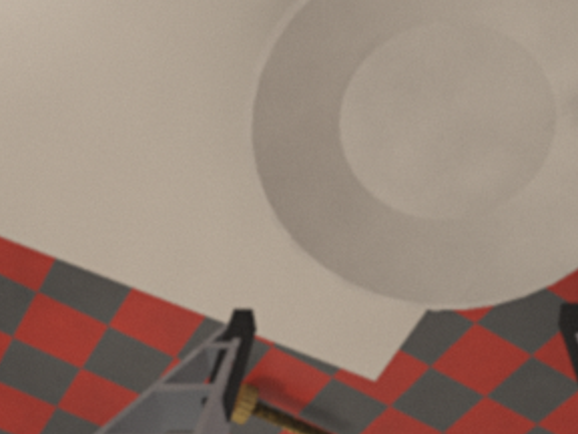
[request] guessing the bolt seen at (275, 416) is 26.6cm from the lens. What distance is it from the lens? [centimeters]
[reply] 32.9
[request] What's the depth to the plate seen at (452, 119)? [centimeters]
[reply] 23.3
